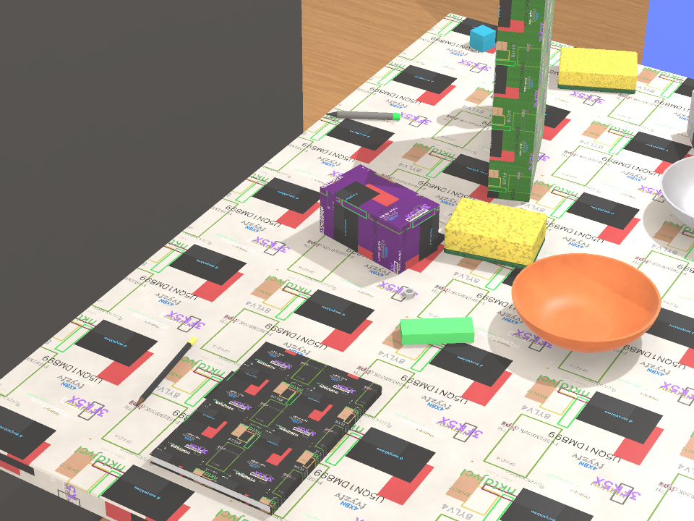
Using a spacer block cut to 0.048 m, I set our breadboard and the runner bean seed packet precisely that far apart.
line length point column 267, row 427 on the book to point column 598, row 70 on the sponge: 0.9 m
